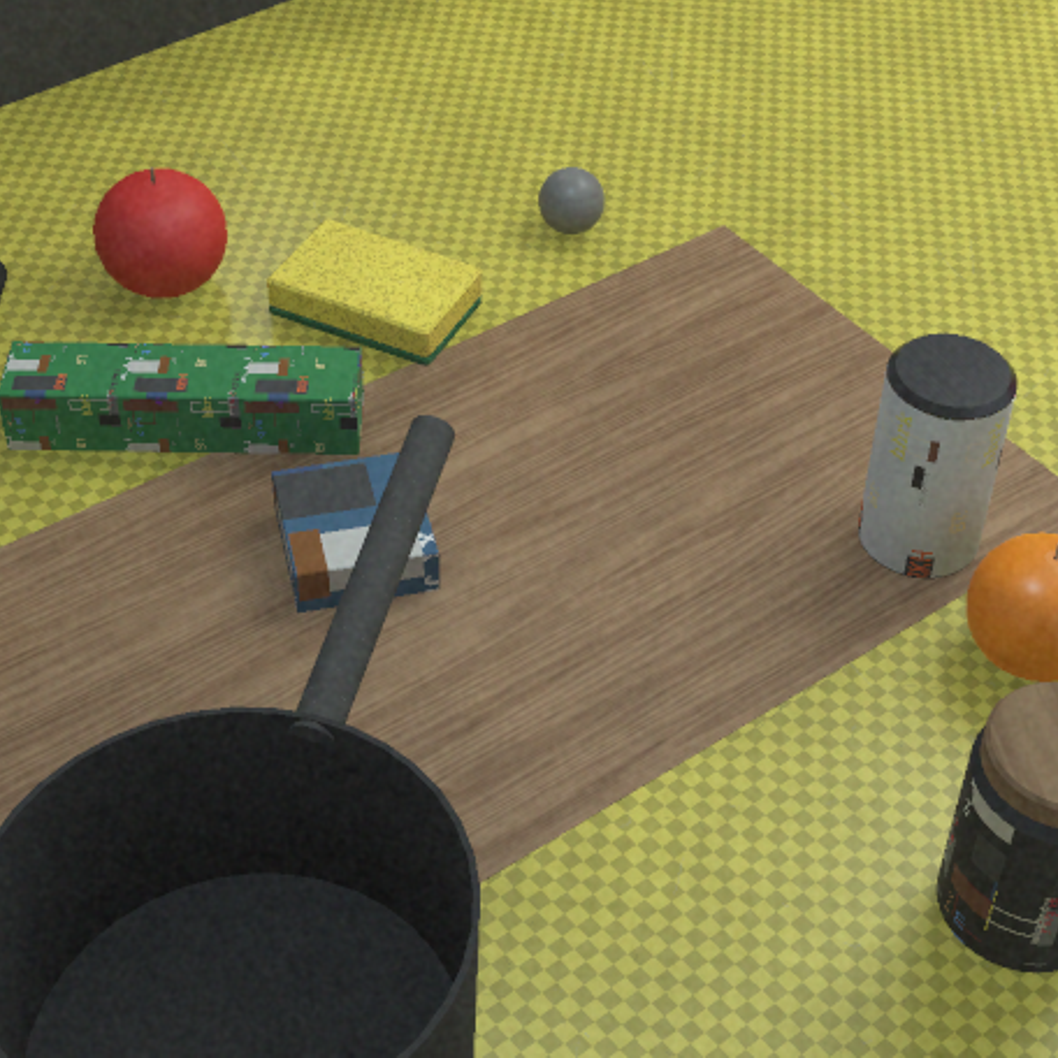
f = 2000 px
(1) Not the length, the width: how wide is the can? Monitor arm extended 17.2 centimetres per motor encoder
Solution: 6.5 centimetres.
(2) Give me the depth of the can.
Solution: 100.5 centimetres.
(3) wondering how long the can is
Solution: 13.1 centimetres.
